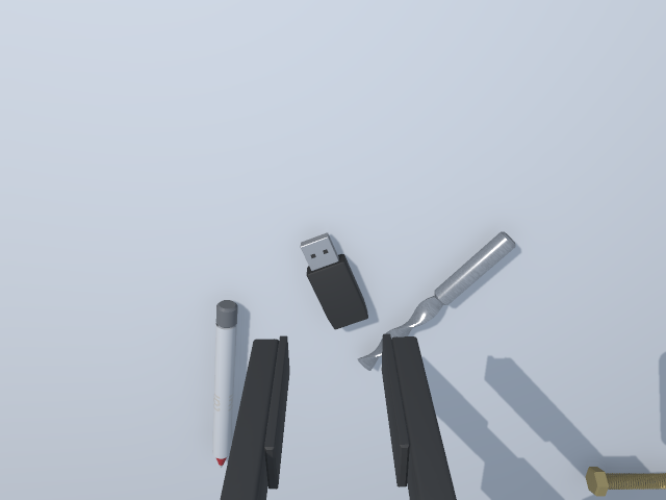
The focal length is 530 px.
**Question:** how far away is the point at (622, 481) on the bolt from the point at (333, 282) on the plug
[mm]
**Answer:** 193 millimeters

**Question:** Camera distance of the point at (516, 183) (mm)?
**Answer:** 207 millimeters

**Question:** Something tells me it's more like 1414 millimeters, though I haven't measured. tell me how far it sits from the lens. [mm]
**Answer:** 207 millimeters

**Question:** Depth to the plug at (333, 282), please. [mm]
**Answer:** 217 millimeters

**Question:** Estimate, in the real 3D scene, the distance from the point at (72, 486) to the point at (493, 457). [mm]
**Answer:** 223 millimeters

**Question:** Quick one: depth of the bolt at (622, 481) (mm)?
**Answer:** 275 millimeters

